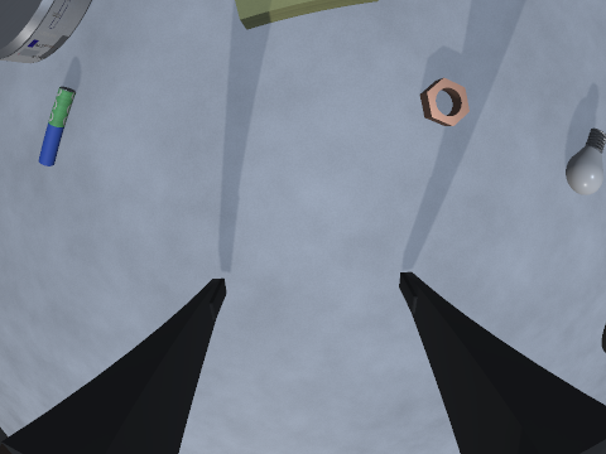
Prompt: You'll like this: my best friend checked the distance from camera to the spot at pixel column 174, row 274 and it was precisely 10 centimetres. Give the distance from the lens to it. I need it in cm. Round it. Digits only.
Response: 10

